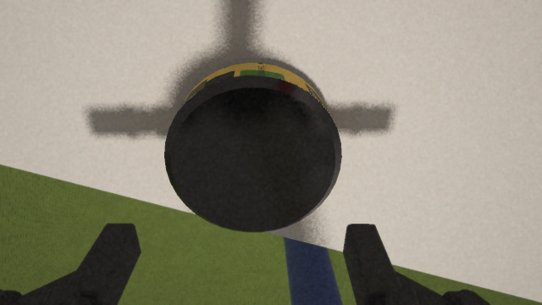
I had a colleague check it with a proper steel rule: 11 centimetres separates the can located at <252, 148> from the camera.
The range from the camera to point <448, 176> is 14.9 centimetres.
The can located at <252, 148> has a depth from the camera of 11 centimetres.
